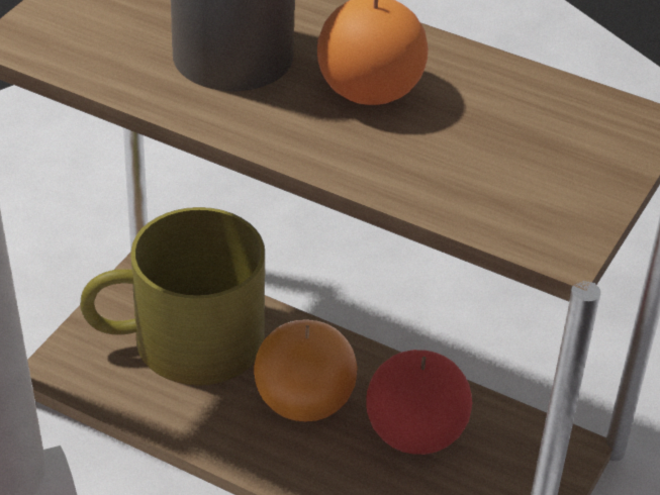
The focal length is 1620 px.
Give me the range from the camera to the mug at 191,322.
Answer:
107 cm
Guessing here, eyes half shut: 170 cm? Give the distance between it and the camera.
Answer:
107 cm
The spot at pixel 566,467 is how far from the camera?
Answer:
107.2 cm
